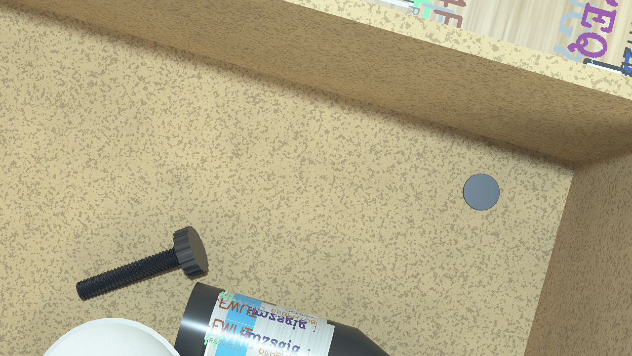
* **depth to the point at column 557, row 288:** 22.9 in
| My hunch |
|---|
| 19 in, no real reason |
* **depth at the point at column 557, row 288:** 22.9 in
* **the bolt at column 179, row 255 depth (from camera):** 23.2 in
